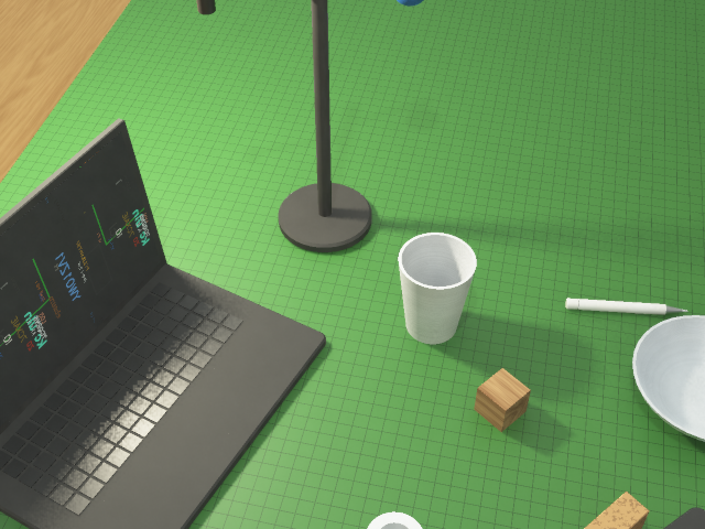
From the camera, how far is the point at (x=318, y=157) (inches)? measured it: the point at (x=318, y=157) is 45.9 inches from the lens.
45.9 inches

